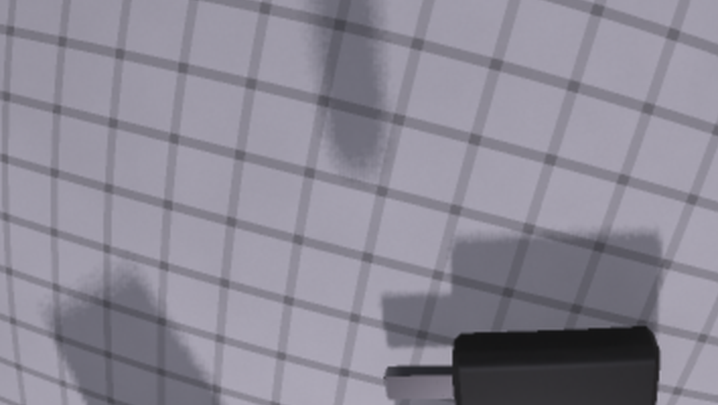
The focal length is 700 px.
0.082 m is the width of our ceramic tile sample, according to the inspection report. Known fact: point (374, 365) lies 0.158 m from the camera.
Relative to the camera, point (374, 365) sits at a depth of 0.158 m.
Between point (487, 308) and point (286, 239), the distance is 0.046 m.
